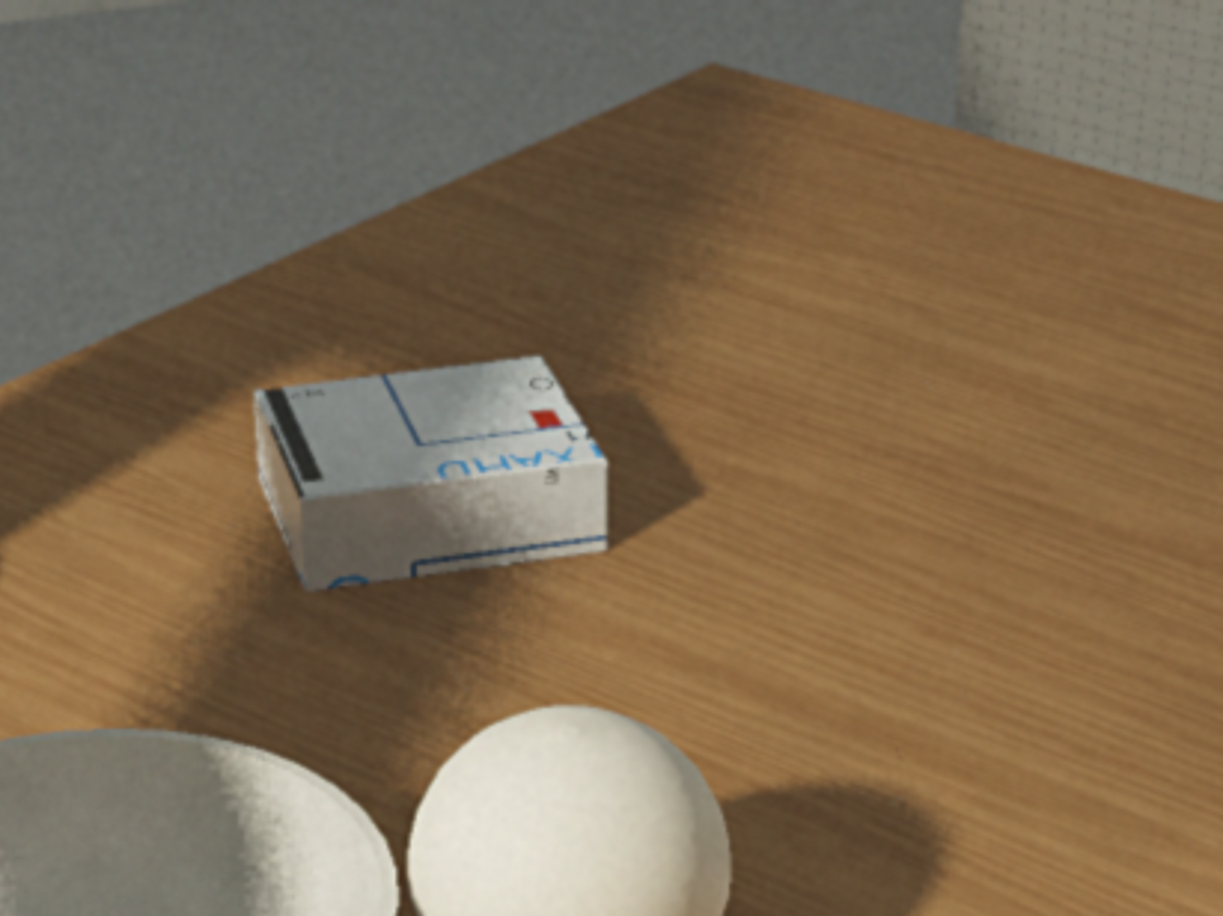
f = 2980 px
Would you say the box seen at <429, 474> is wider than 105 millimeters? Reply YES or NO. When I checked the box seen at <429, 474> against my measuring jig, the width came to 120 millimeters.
YES
